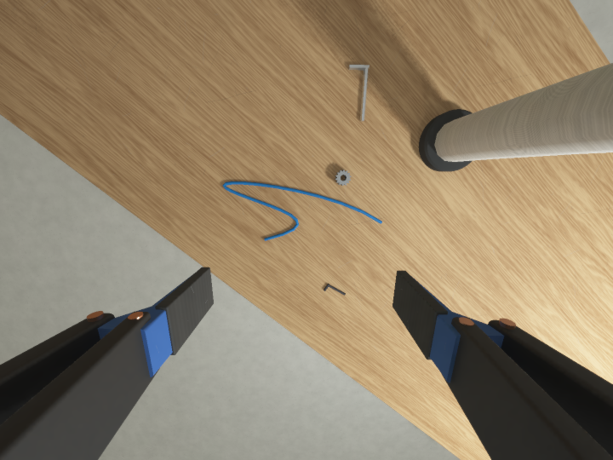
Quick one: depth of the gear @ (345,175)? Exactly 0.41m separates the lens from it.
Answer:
0.41m
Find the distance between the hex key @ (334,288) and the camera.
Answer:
0.484m
